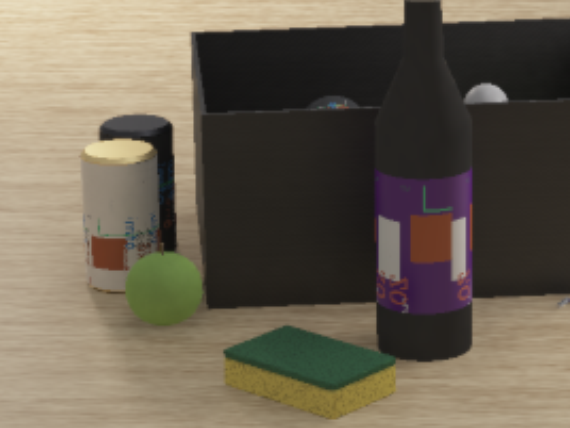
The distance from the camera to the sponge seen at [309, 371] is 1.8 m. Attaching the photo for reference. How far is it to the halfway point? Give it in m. Going by the figure you gave, it's 0.9 m.
